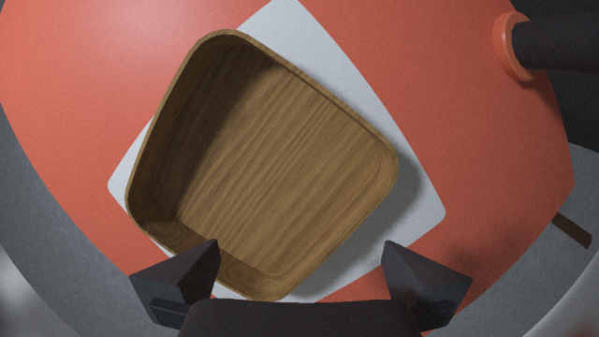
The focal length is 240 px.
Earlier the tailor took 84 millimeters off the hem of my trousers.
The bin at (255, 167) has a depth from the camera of 243 millimeters.
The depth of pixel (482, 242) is 281 millimeters.
